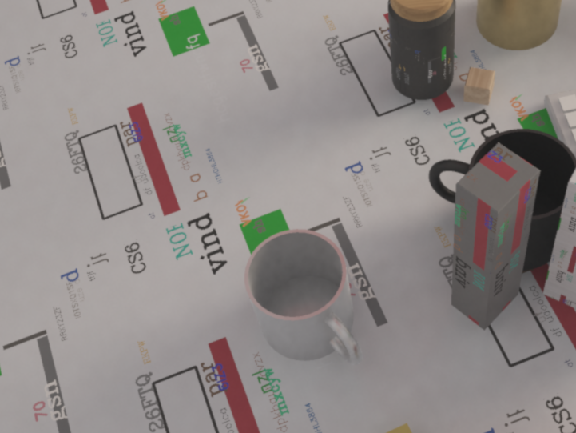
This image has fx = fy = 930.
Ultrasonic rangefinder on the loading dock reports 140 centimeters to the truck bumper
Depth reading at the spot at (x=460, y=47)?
Looks like 94.7 centimeters.
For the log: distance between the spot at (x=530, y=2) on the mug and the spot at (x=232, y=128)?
About 31.1 centimeters apart.
